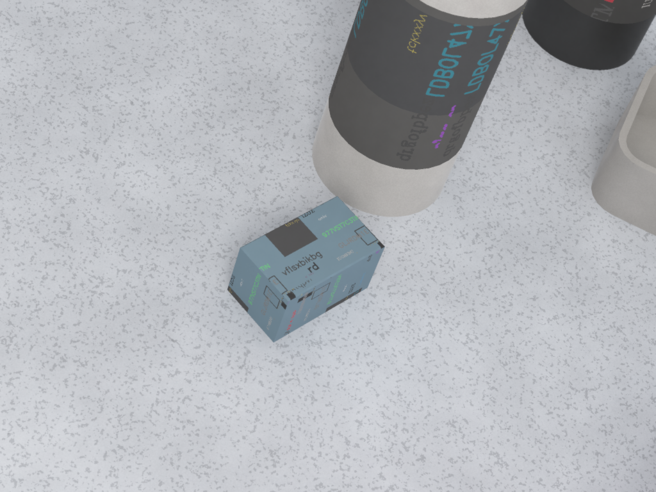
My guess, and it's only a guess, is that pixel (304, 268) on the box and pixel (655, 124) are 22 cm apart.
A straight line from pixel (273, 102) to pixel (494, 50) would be 16 cm long.
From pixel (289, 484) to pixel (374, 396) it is 7 cm.
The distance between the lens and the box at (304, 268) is 75 cm.
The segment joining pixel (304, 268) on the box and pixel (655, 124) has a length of 28 cm.
